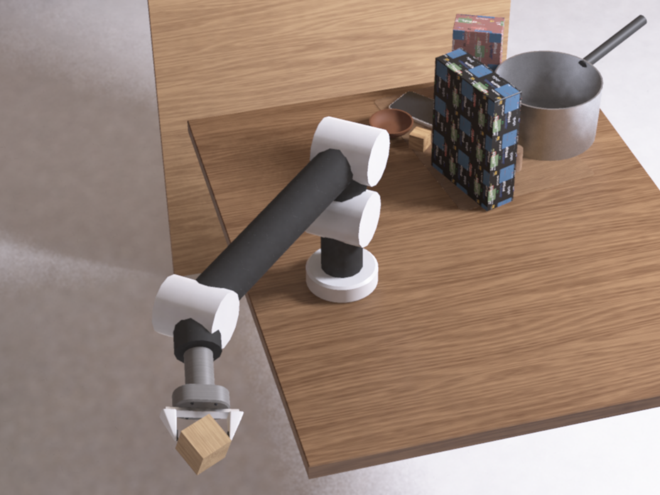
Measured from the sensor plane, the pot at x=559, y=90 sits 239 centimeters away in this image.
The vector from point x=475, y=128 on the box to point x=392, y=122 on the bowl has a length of 25 centimeters.
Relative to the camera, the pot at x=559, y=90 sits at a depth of 239 centimeters.
